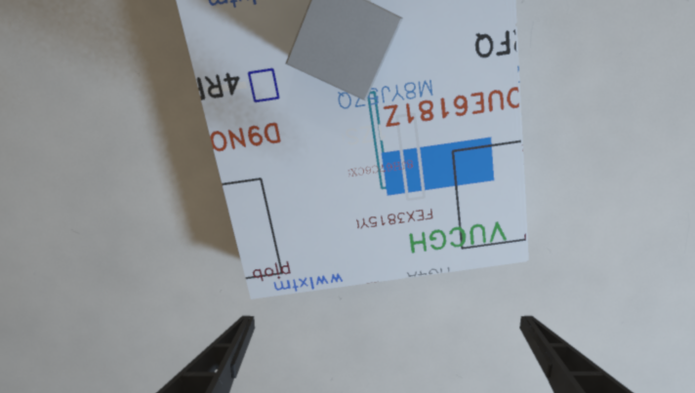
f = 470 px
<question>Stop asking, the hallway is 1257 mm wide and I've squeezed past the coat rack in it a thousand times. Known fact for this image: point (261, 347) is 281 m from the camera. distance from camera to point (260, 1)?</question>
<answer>195 mm.</answer>
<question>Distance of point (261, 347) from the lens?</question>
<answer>It looks closer to 281 mm, so I'd double-check that 281 m.</answer>
